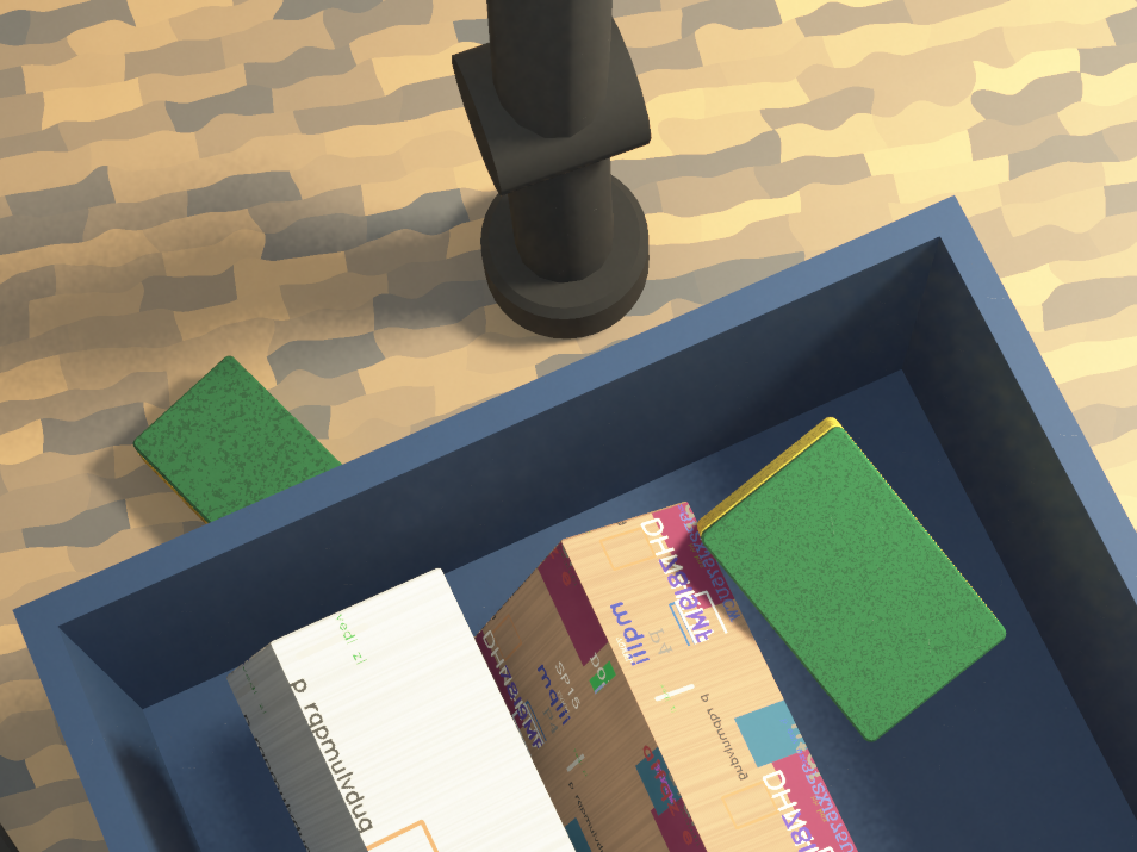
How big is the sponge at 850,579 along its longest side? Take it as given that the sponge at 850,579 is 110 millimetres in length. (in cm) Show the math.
Physical size = 11.0 cm (your figure)
There's nothing to calculate: the length is 11.0 cm.
